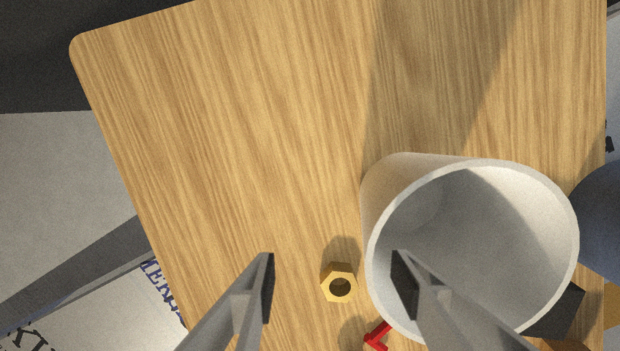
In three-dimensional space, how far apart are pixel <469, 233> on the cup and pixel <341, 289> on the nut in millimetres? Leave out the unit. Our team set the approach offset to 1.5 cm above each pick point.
101
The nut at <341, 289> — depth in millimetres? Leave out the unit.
218
